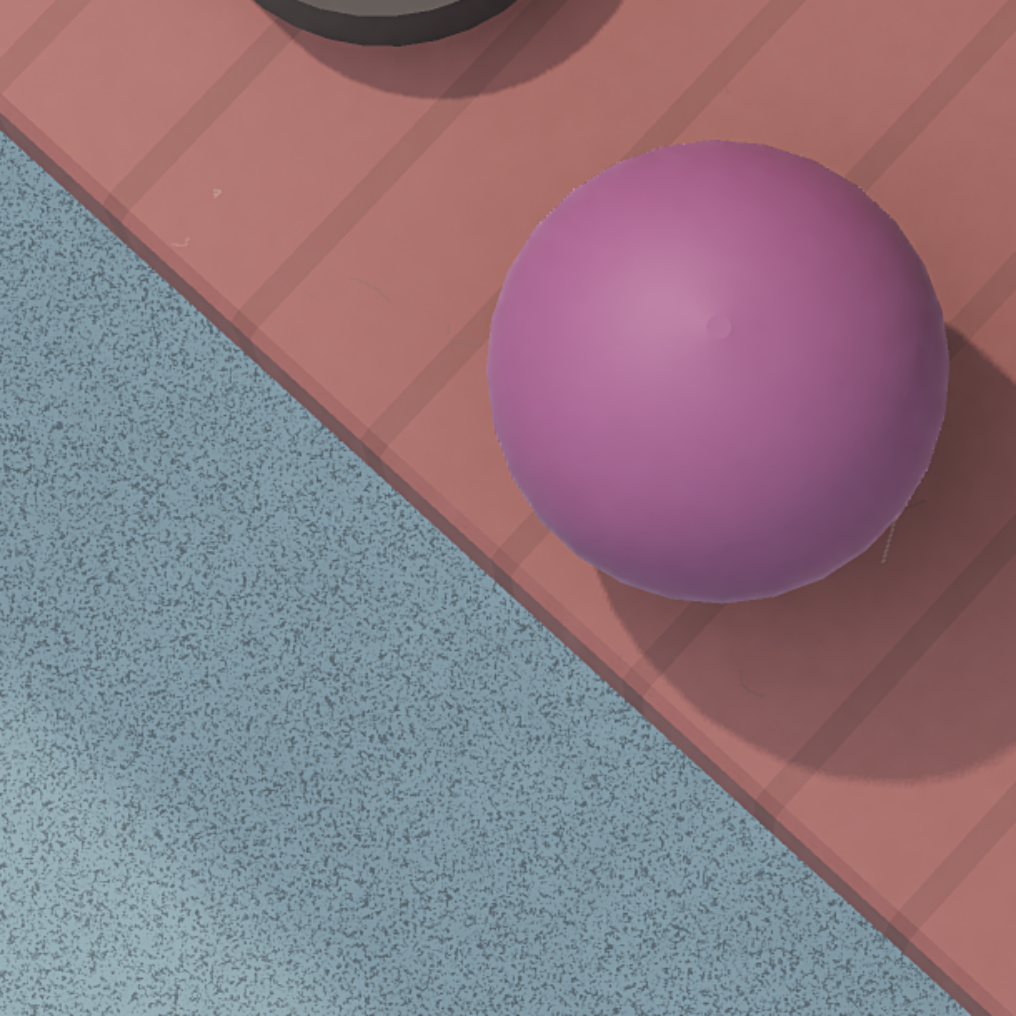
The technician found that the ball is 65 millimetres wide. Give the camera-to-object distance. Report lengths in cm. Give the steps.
Physical size = 6.5 cm (as stated)
Edge pixels: (490, 402), (945, 341)
Apparent size = sqrt((945 - 490)^2 + (402 - 341)^2) = 459 px
Focal length: about 5750 px
Distance = focal length * physical size / apparent size = 5750 * 6.5 / 459 = 81.4 cm
